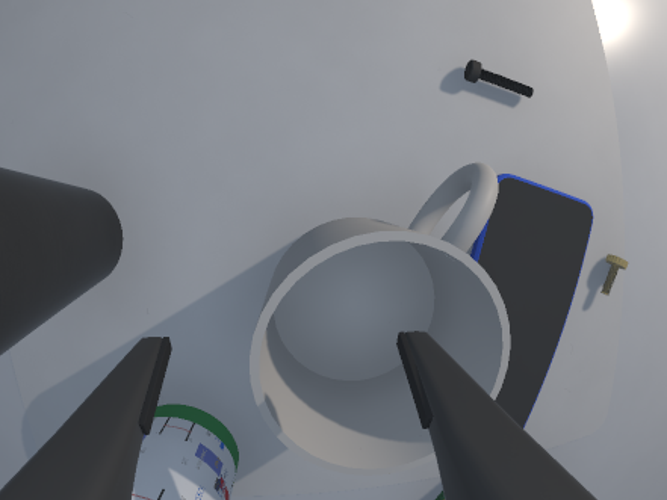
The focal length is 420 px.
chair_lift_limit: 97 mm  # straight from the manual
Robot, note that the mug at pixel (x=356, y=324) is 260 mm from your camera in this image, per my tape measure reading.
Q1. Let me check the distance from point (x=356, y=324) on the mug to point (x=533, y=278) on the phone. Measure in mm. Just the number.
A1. 121

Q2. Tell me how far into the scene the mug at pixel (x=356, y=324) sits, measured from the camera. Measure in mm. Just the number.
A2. 260

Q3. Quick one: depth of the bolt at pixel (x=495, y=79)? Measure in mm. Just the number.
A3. 243

